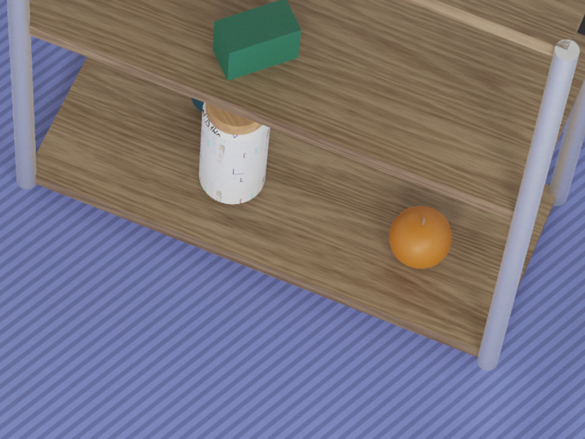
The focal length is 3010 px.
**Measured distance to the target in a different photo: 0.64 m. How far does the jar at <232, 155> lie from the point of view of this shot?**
It's 2.86 m away.

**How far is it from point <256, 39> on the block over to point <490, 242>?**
~0.41 m

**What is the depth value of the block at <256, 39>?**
It's roughly 2.66 m from the lens.

